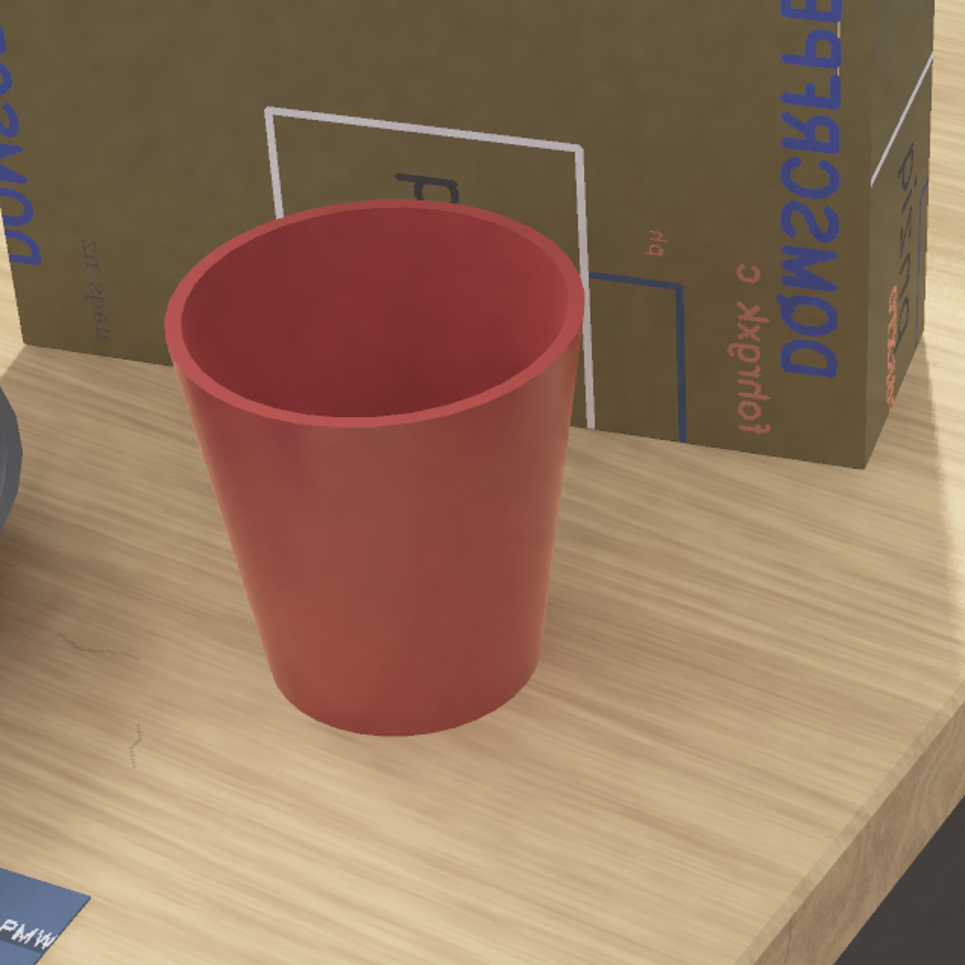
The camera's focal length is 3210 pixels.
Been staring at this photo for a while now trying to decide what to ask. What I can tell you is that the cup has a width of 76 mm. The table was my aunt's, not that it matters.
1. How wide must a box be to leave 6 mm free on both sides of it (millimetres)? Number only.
88
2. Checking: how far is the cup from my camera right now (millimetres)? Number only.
645
